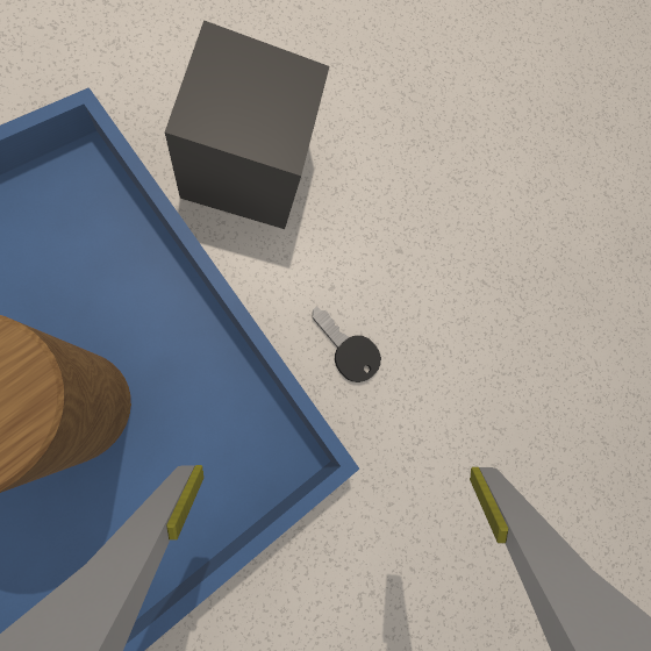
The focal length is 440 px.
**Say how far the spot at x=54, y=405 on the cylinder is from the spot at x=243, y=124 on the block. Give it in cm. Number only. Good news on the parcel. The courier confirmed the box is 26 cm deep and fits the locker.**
12.8

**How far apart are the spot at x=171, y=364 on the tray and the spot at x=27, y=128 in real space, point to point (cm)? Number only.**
12.2

